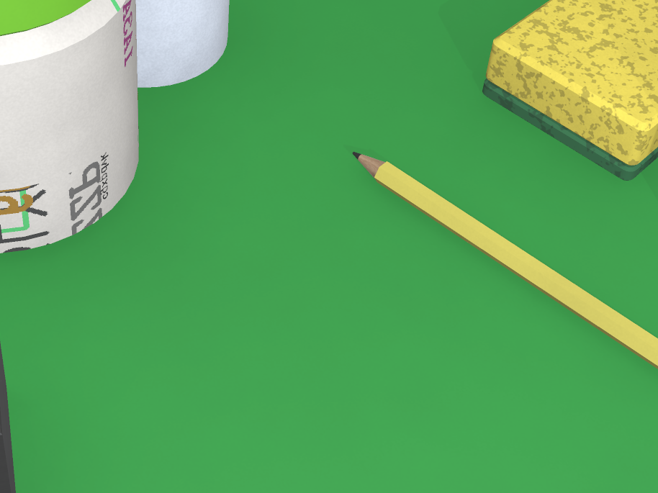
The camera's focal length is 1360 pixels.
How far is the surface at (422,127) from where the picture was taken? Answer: about 46.7 centimeters
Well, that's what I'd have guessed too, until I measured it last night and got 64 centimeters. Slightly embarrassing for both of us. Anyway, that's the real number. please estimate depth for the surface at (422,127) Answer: 64 centimeters
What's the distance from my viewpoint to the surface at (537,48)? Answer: about 63.3 centimeters
